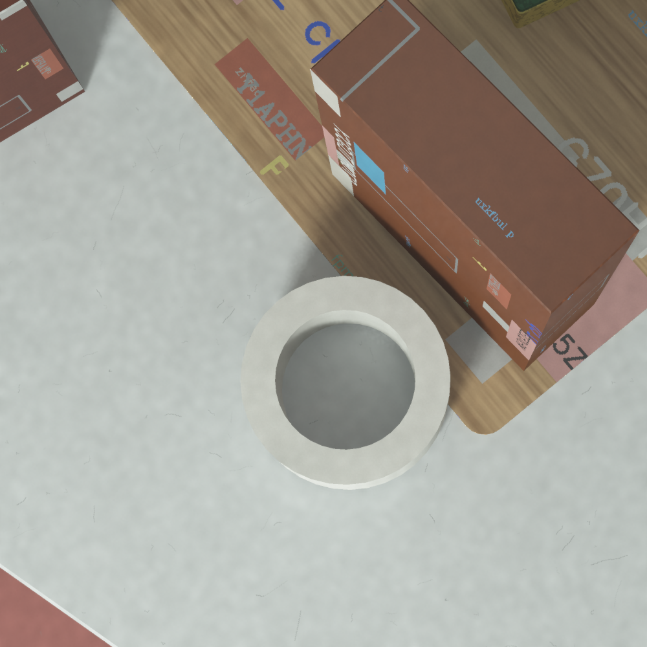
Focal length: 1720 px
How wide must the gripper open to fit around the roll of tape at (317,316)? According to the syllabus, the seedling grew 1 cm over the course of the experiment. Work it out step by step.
Depth ~ 93.0 cm
Opposite edges: (272, 306), (422, 457)
Size in pixels = sqrt((422 - 272)**2 + (457 - 306)**2) = 213 px
Actual size = depth * size in pixels / focal length = 93.0 * 213 / 1720 = 11.5 cm
